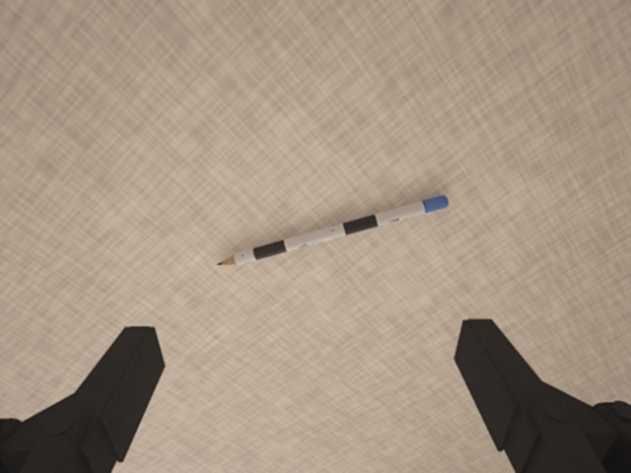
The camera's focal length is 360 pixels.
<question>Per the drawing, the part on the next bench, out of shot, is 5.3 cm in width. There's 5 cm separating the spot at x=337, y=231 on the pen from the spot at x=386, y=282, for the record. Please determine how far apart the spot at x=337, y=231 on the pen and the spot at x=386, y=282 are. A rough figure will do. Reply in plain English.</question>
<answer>I get 5 cm.</answer>
